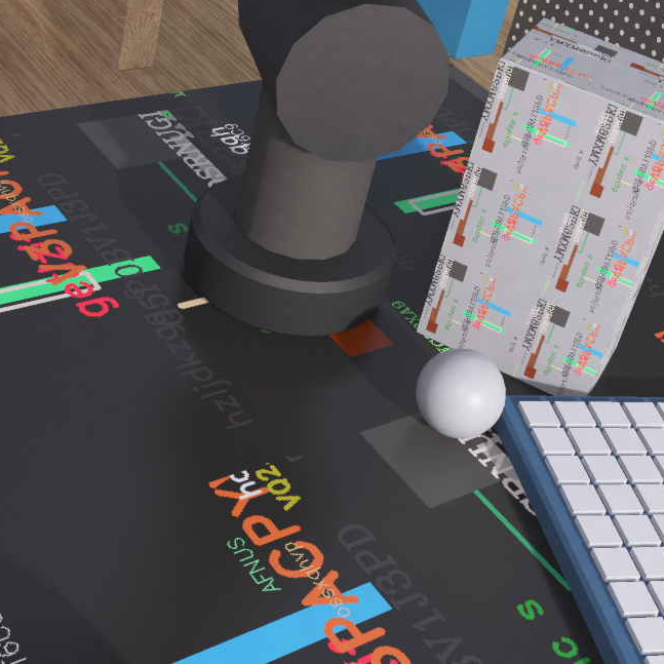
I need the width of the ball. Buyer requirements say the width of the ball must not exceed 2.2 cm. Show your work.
Distance ≈ 65.5 cm
Edges: (416, 393), (505, 393)
Apparent span = 505 - 416 = 89 px
Focal length ≈ 1390 px
Actual span = distance × apparent span / focal length = 65.5 × 89 / 1390 = 4.2 cm
